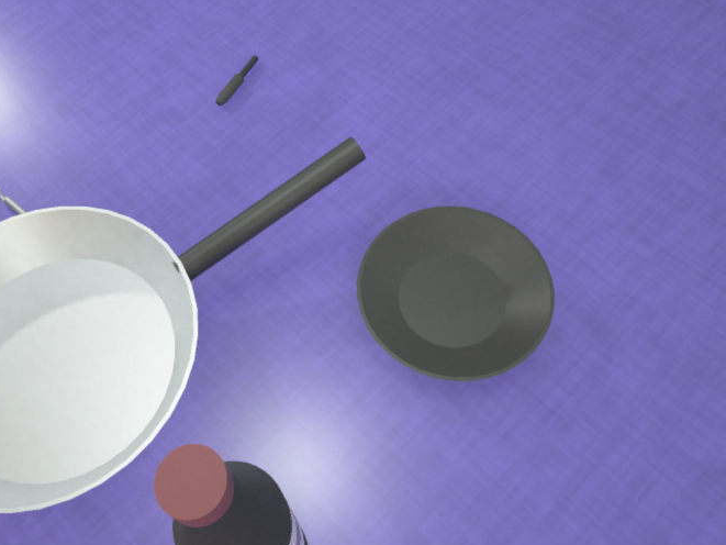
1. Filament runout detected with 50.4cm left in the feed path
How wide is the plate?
14.8cm
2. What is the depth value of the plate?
57.3cm
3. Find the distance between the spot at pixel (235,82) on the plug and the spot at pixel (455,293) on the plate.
29.6cm
